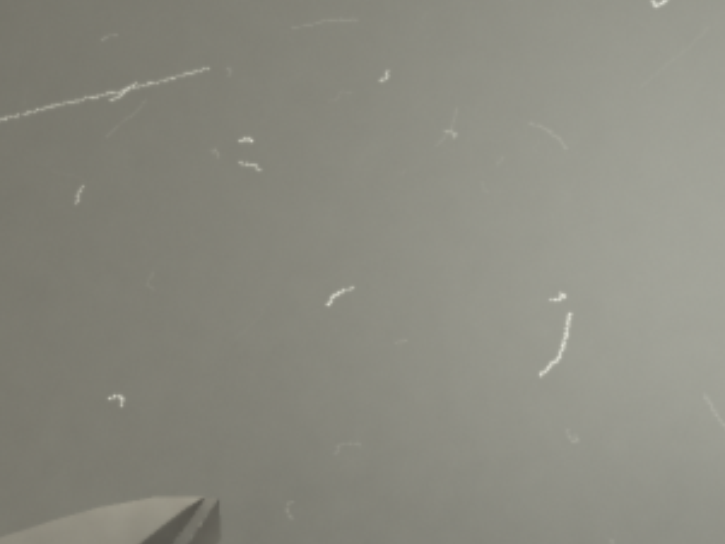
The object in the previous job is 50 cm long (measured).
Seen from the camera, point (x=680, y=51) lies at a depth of 30.6 cm.
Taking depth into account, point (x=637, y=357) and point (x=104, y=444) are 15.5 cm apart.
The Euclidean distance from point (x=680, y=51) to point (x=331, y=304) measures 14.7 cm.
